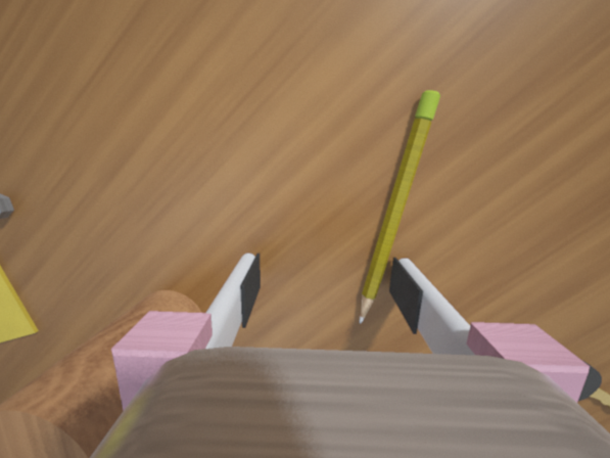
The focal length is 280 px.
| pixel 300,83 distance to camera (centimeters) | 13 |
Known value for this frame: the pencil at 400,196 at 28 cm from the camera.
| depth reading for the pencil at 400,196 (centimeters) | 28 |
